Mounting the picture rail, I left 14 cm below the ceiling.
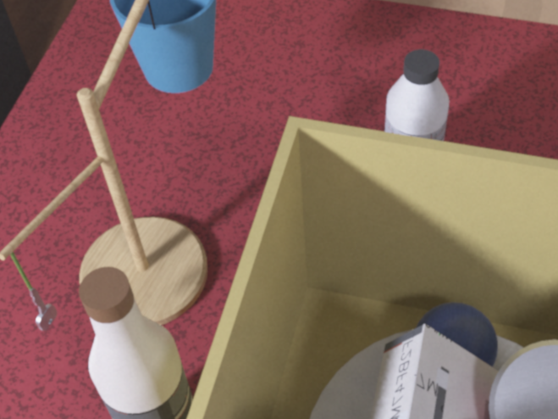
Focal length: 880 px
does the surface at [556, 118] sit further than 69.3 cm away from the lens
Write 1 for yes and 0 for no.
1
